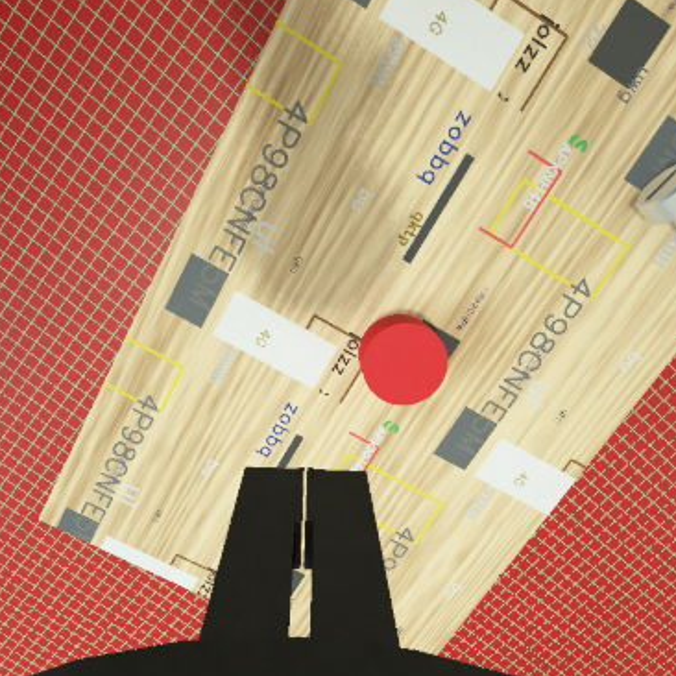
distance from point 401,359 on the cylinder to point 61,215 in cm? 25 cm or so.
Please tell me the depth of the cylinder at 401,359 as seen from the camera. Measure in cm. Close to 36.7 cm.
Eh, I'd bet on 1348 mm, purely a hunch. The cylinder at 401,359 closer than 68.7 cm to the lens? Yes.
